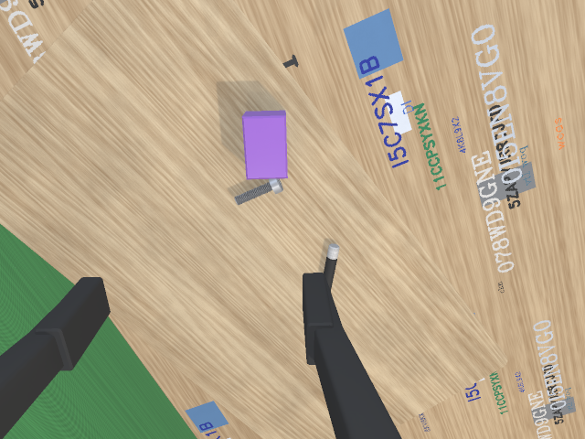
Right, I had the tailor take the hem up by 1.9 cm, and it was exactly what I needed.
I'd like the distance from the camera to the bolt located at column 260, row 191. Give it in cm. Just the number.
31
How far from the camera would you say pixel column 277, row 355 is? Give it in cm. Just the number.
38.7
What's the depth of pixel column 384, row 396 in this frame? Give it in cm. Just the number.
41.1
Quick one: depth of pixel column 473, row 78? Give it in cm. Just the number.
29.1
